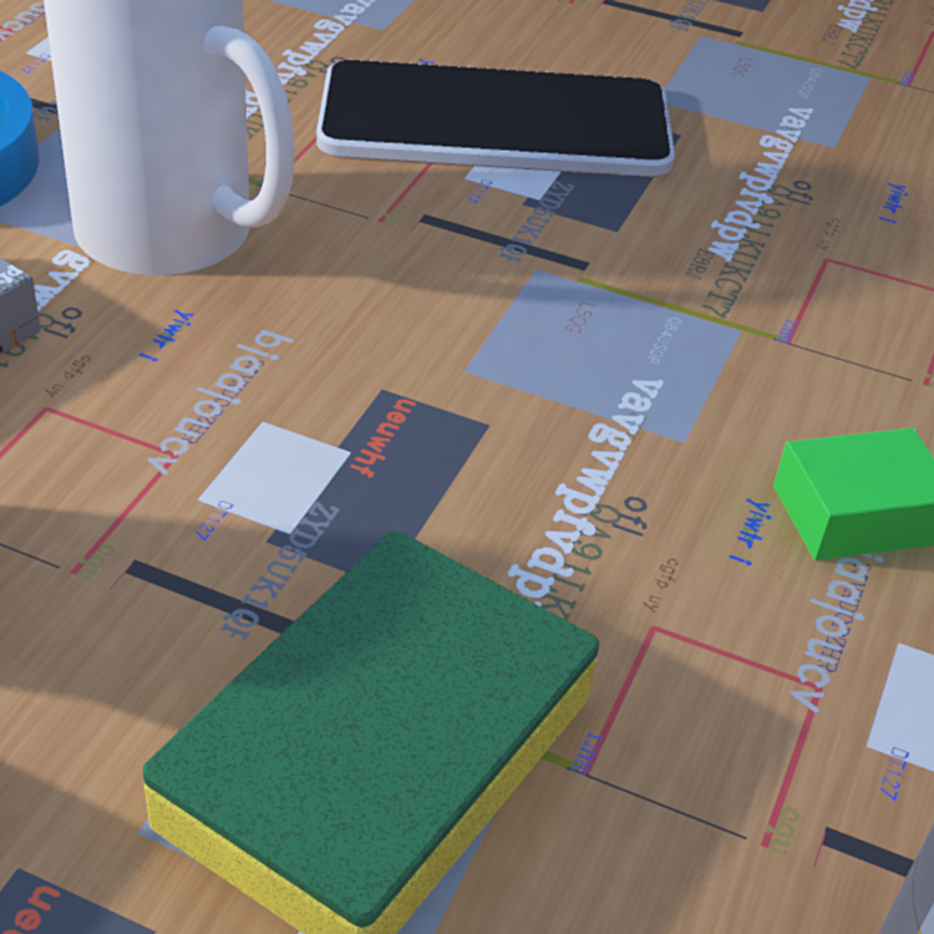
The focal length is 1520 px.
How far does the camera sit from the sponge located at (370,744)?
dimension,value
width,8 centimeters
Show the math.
Real size ≈ 8.0 cm (your figure)
Edge pixels: (268, 646), (485, 824)
Size in the image = √((485 − 268)² + (824 − 646)²) = 281 px
Distance from the camera = focal length × real size / size in the image = 1520 × 8.0 / 281 = 43.3 cm
